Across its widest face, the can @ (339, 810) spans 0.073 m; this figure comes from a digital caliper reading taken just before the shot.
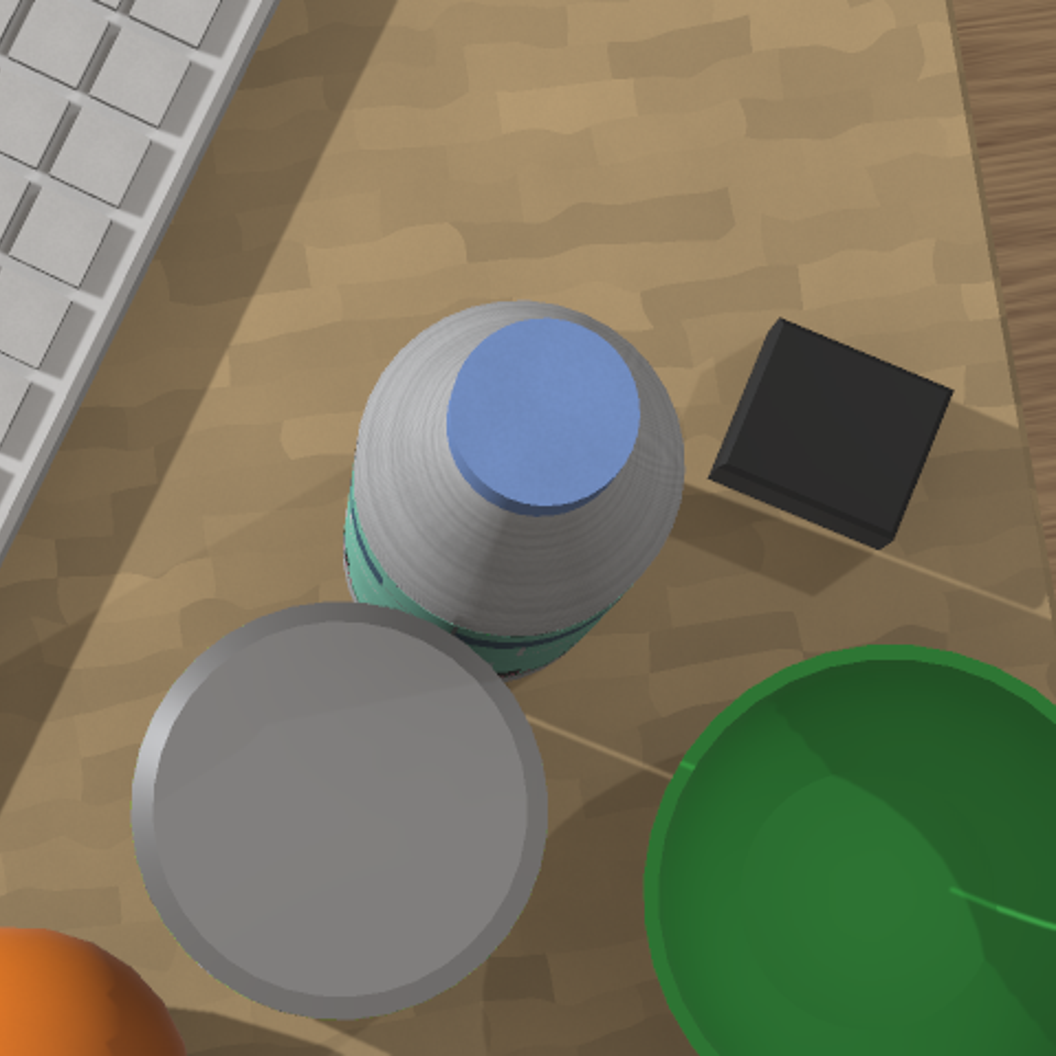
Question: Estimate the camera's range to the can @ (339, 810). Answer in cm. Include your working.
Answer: True size = 7.3 cm, as given
Endpoints: (134, 797), (546, 823)
Size in pixels = √((546 - 134)² + (823 - 797)²) = 413 px
Focal length ≈ 3310 px
Depth = focal length × true size / size in pixels = 3310 × 7.3 / 413 = 58.5 cm
